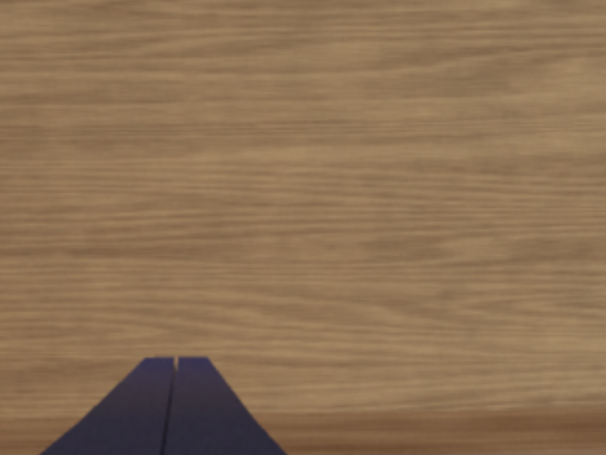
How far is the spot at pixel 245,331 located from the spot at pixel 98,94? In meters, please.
0.32m
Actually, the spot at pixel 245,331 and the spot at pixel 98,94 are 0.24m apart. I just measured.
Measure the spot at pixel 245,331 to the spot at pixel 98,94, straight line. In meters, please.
0.24m
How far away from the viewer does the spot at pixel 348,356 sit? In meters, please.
0.76m
